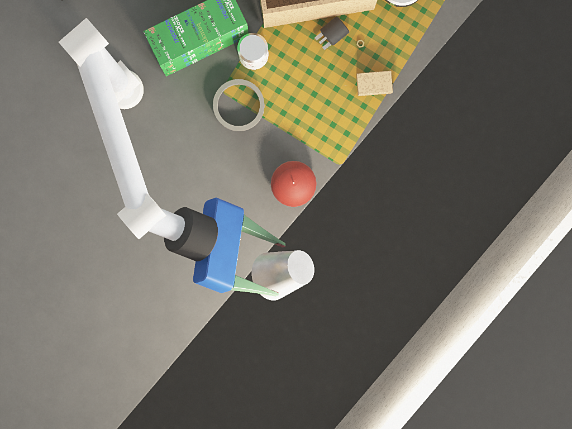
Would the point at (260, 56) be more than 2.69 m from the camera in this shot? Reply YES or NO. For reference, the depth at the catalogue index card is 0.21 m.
YES
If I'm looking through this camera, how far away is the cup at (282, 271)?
3.81 m
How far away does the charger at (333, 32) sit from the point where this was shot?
4.18 m
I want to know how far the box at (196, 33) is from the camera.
4.01 m
